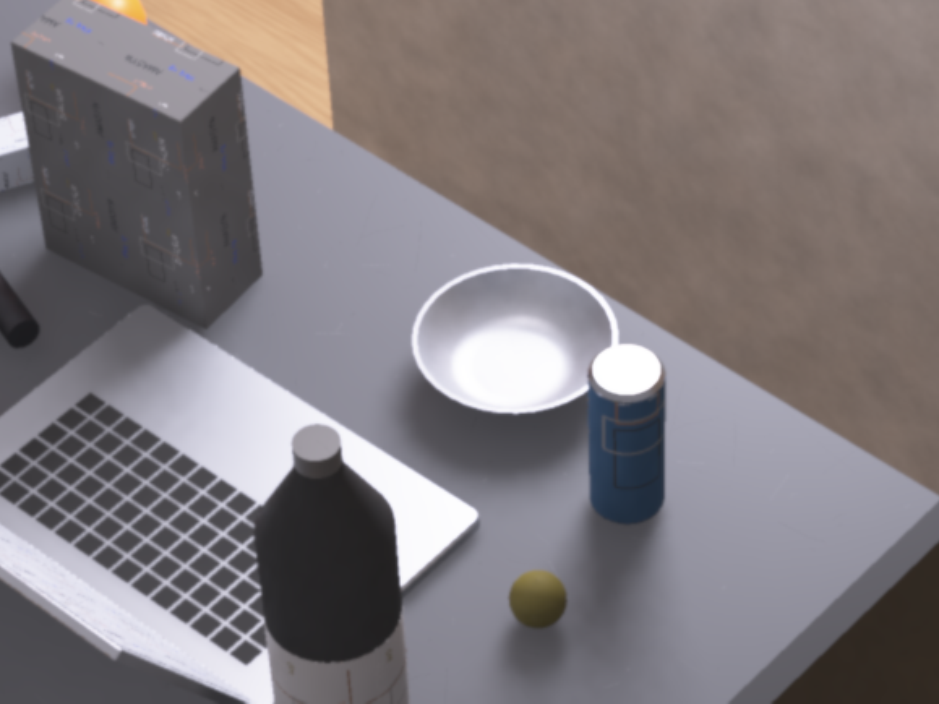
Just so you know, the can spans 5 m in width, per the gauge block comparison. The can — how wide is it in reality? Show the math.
5 m can't be right, so I'll go by the picture.
Depth ≈ 233.5 cm
Opposite edges: (589, 434), (664, 434)
Size in the image = 664 − 589 = 75 px
Focal length ≈ 3410 px
Actual size = depth × size in the image ÷ focal length = 233.5 × 75 ÷ 3410 = 5.1 cm
